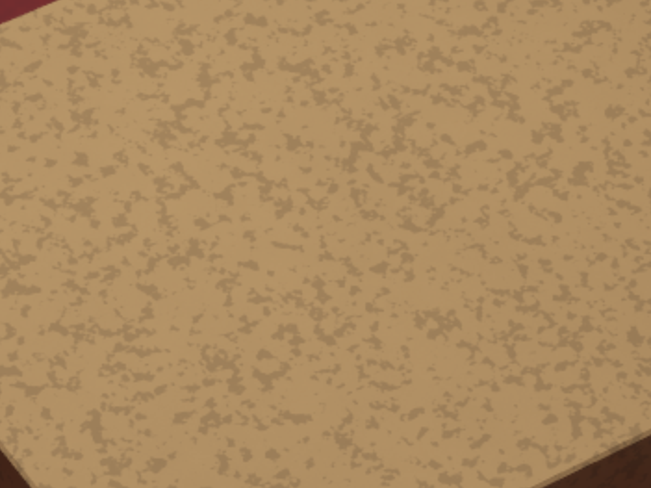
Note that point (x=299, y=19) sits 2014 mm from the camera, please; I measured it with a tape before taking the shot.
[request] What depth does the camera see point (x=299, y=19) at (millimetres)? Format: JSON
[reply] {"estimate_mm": 2014}
